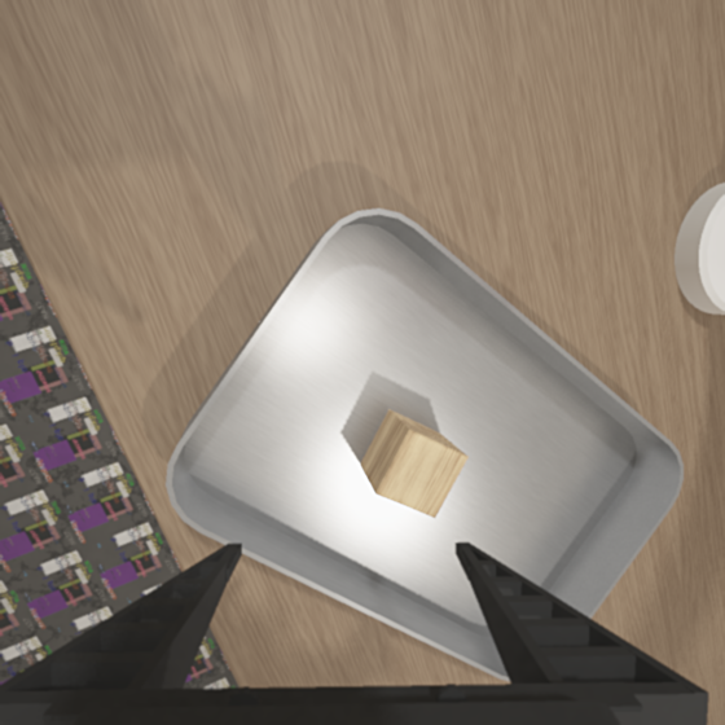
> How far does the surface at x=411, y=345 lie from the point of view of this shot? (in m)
0.258
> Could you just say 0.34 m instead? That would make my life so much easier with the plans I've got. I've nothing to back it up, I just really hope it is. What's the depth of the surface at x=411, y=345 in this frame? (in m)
0.258
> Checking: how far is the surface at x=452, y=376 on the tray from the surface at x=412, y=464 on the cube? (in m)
0.067
